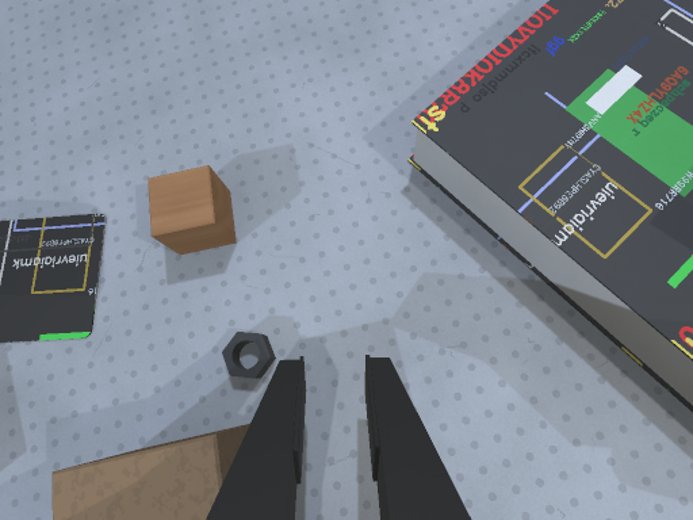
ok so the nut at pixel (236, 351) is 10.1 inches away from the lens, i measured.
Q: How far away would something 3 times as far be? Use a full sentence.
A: That would be 30.3 inches.
